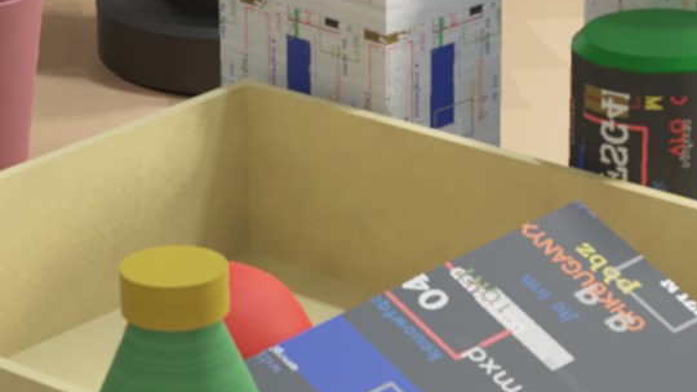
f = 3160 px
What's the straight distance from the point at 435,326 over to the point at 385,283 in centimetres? It's about 18.5 centimetres.
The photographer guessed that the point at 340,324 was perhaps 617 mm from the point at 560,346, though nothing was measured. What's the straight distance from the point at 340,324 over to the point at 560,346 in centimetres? It's about 7.6 centimetres.
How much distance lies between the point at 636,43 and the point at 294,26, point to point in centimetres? roughly 16 centimetres
